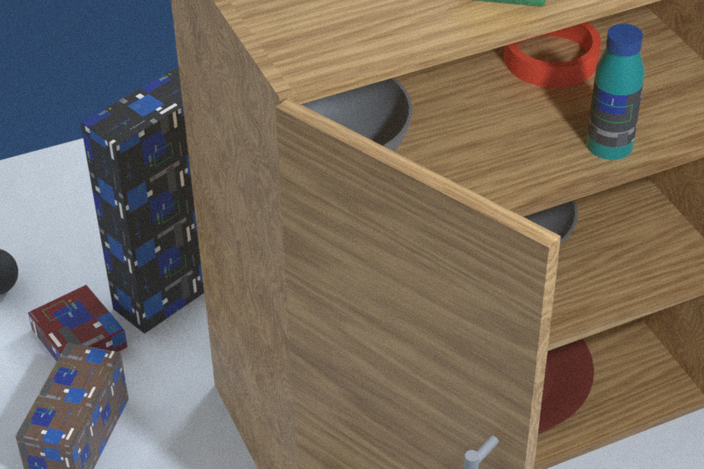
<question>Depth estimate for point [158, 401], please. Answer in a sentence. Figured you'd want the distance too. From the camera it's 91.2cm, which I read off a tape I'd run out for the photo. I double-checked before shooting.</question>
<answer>I'll go with the given 91.2cm.</answer>
